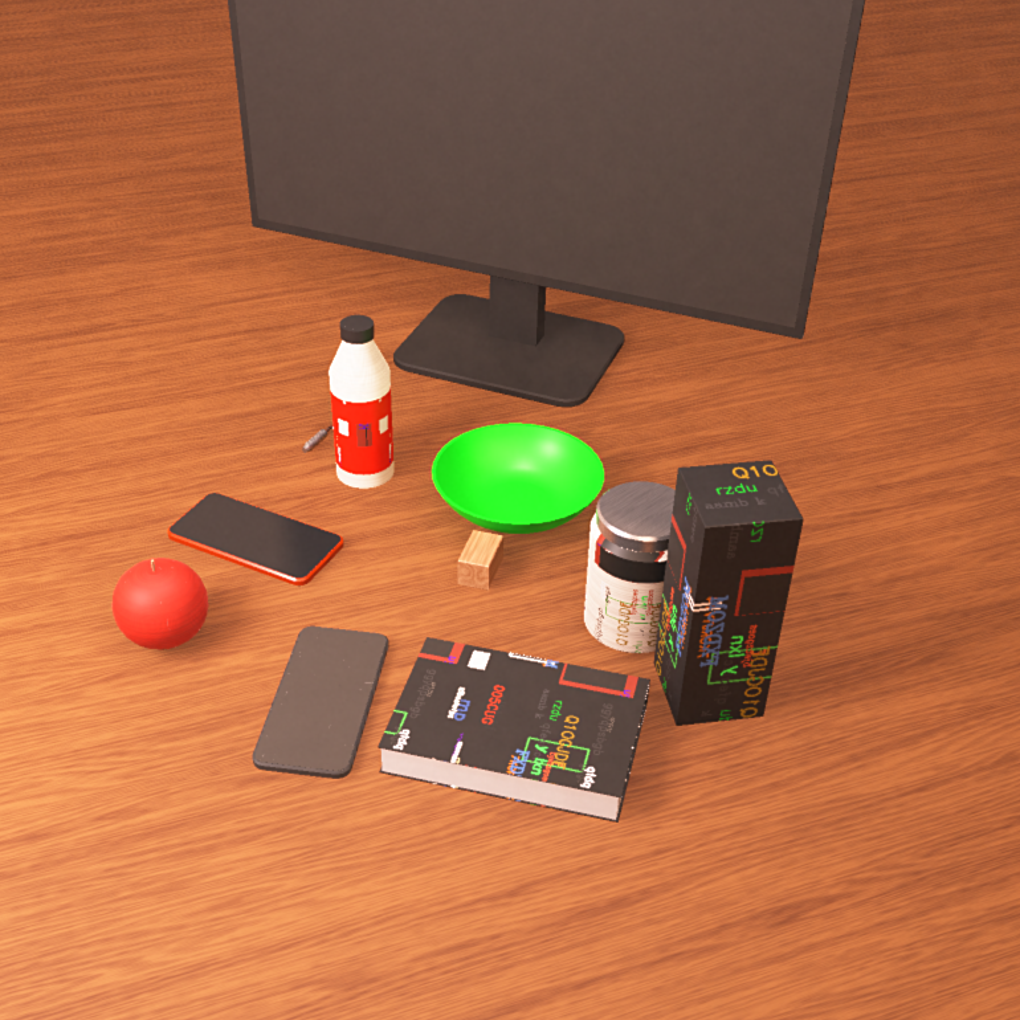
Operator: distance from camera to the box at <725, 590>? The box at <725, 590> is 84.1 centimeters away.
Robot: 84.1 centimeters
